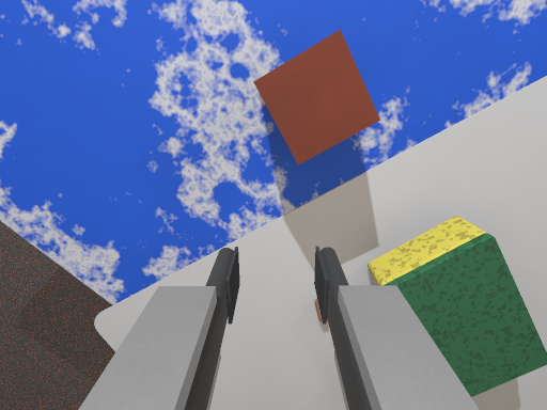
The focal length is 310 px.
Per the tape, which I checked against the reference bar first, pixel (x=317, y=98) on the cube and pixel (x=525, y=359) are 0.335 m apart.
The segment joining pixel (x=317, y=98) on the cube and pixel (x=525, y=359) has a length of 0.335 m.
